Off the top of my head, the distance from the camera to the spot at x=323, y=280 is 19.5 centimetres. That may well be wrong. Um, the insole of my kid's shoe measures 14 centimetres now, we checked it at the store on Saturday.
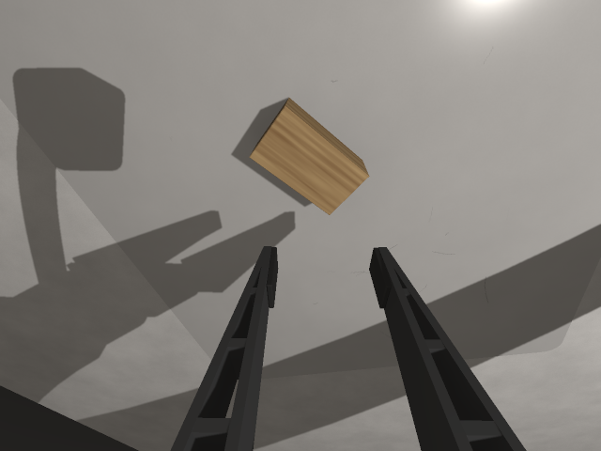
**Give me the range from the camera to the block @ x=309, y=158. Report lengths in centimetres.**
Its depth is about 14.4 centimetres.

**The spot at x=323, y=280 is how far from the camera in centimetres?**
Its depth is about 23.1 centimetres.

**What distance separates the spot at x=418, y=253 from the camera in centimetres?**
About 21 centimetres.

